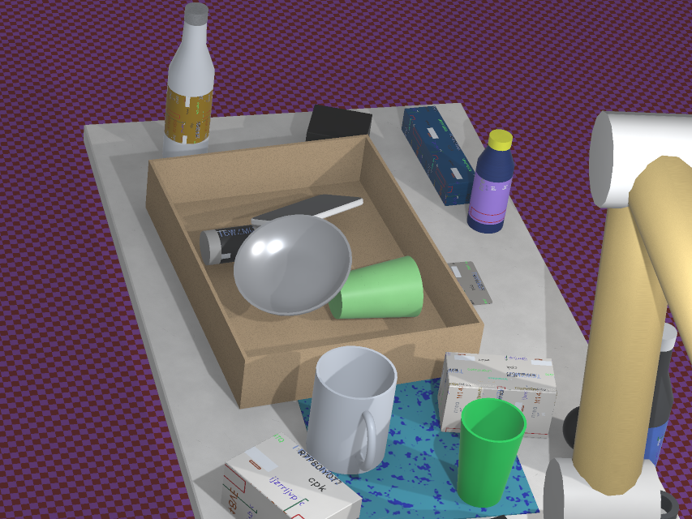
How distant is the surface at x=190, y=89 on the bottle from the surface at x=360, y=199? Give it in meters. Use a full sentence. The segment joining the surface at x=190, y=89 on the bottle and the surface at x=360, y=199 has a length of 0.26 meters.
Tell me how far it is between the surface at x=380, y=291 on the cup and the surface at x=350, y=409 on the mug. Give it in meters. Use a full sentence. Between the surface at x=380, y=291 on the cup and the surface at x=350, y=409 on the mug, the distance is 0.27 meters.
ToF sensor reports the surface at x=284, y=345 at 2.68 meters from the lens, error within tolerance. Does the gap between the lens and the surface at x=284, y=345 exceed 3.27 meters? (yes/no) No
